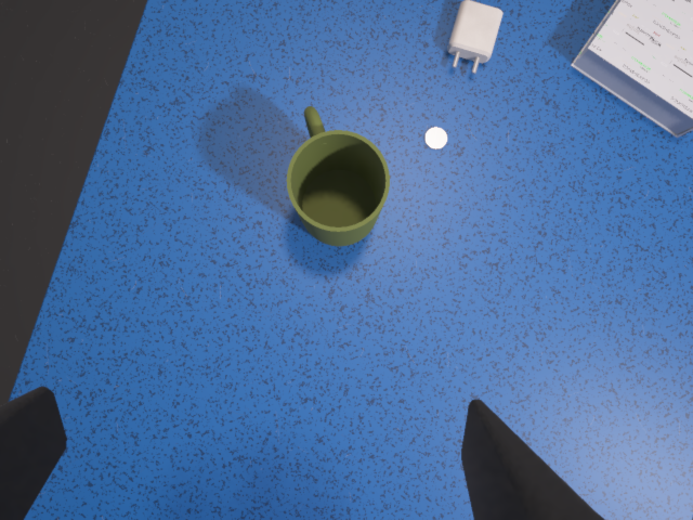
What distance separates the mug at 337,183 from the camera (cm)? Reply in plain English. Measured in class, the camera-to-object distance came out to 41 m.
Roughly 41 cm. The 41 m figure must have the wrong number or unit.
